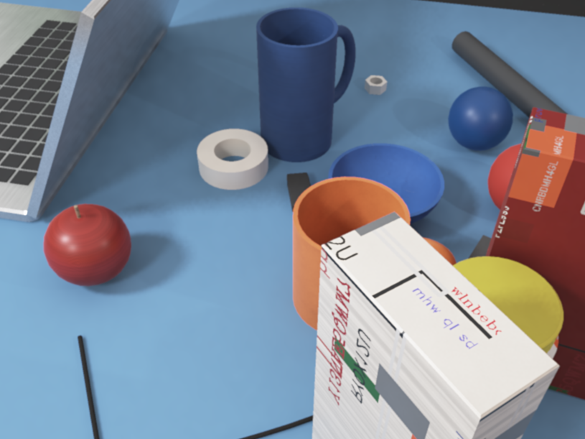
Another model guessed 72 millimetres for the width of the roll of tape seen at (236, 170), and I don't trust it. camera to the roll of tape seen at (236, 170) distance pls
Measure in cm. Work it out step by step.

Actual size ≈ 5.8 cm
Edges: (198, 160), (267, 157)
Size in pixels = sqrt((267 - 198)^2 + (160 - 157)^2) = 69 px
Focal length ≈ 650 px
Distance = focal length * actual size / size in pixels = 650 * 5.8 / 69 = 54.6 cm
